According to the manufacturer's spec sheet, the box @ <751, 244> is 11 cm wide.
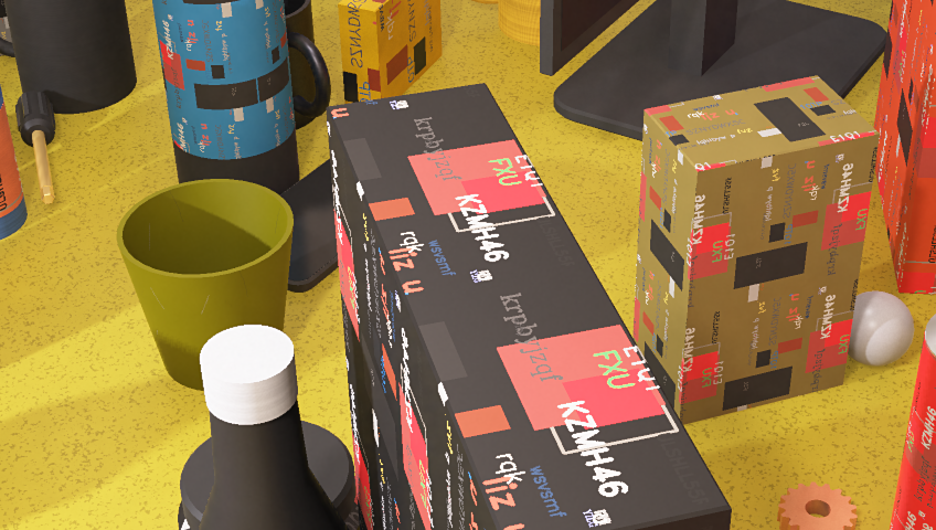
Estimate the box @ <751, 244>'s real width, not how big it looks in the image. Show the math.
True size = 11.0 cm, as given
No estimate is needed, so the answer is 11.0 cm.
